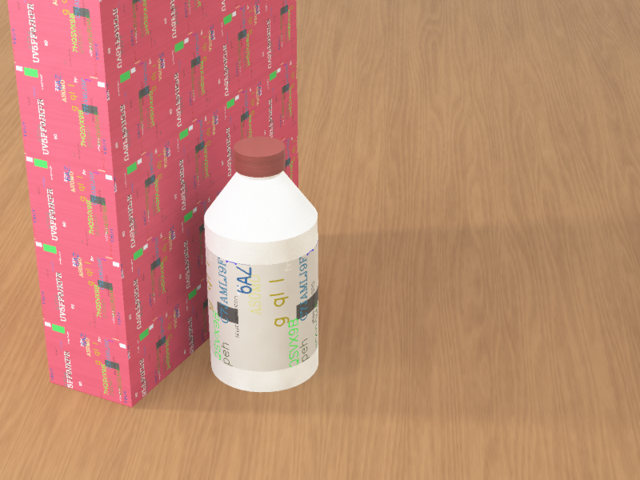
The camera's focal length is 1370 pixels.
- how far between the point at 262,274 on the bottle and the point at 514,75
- 59.1 centimeters
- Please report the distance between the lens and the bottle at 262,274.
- 80.1 centimeters
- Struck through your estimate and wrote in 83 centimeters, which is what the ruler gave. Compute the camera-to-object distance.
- 83 centimeters
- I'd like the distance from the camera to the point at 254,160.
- 81.7 centimeters
